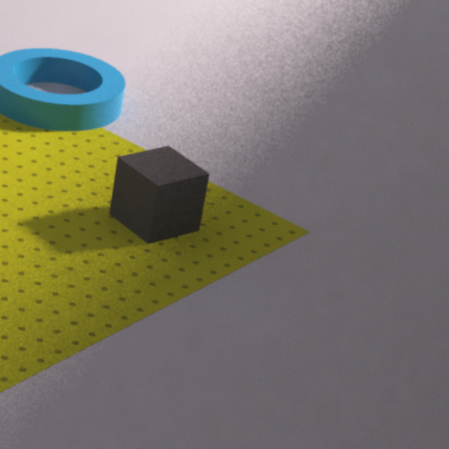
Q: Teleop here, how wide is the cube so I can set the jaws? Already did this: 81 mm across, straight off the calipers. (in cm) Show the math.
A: Physical size ≈ 8.1 cm (from the question)
There's nothing to calculate: the width is 8.1 cm.
